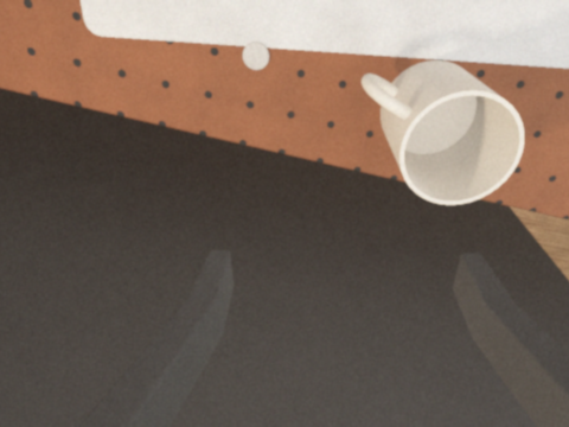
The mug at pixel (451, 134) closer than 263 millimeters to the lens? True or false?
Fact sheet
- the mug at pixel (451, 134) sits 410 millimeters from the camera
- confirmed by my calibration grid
false
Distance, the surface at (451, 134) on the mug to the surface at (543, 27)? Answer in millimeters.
I get 113 millimeters.
